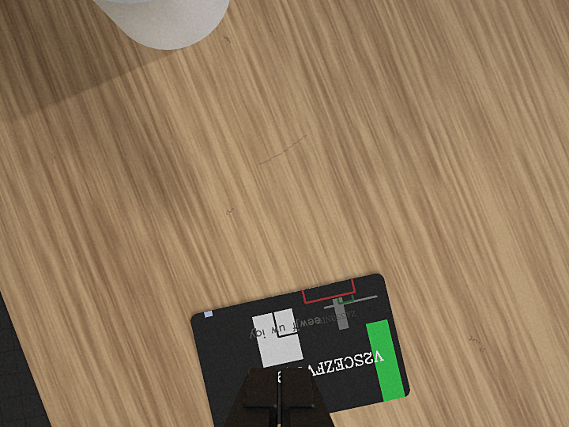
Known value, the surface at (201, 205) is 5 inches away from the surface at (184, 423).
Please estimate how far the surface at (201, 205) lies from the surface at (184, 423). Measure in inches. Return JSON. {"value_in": 5}
